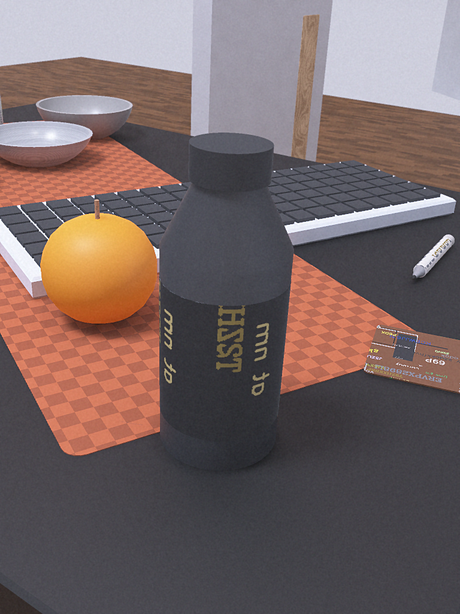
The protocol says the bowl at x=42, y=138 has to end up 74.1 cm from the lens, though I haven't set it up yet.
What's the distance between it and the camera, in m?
About 0.682 m
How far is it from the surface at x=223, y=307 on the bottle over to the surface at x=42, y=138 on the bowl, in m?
About 0.514 m
